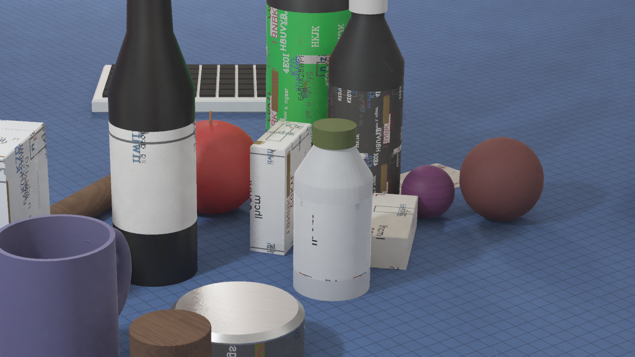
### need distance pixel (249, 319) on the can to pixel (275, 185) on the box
As the crow flies, pixel (249, 319) on the can to pixel (275, 185) on the box is 0.182m.

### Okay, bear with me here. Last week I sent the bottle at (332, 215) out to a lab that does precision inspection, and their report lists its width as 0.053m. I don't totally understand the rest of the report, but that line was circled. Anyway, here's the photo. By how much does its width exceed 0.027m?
That comes to 0.026m.

